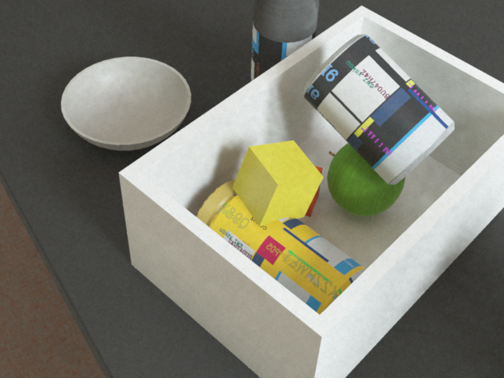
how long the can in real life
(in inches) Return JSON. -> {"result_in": 4.3}
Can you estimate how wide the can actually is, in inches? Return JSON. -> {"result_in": 2.8}
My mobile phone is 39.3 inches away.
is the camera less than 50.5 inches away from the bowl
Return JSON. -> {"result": true}
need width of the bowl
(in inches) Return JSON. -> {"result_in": 4.9}
